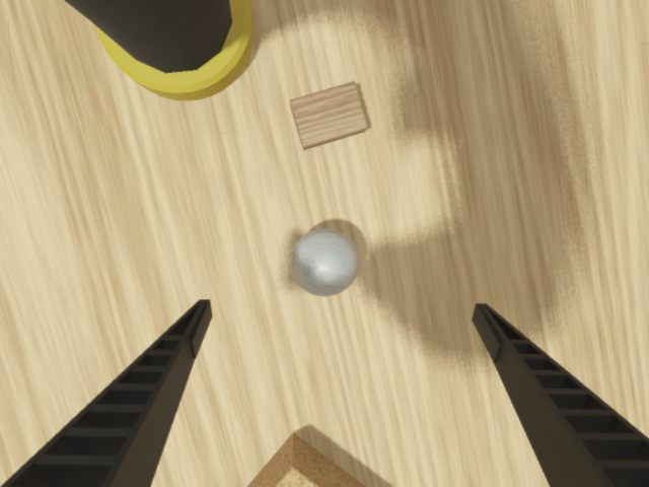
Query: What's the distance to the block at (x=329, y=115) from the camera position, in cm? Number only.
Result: 23.2
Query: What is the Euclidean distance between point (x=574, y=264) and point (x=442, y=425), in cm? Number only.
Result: 15
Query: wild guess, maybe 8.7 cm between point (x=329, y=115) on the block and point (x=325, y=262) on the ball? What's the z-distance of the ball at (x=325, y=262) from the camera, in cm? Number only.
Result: 21.3
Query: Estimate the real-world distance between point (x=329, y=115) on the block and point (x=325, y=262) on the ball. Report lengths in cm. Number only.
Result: 9.2
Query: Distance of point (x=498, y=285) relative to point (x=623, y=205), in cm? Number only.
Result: 10.6
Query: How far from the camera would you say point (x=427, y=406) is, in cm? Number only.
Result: 27.2
